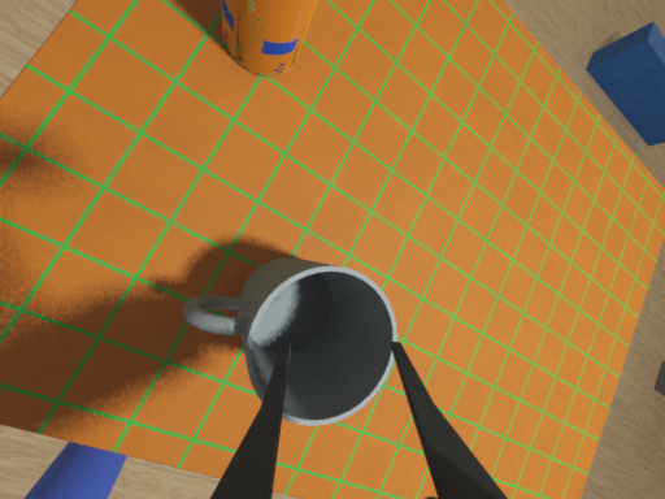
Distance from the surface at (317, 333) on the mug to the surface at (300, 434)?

99 mm

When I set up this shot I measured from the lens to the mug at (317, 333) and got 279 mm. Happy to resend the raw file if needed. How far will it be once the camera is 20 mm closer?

259 mm

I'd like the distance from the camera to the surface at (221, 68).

249 mm

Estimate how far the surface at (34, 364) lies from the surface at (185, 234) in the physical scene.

137 mm

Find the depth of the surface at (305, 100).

275 mm

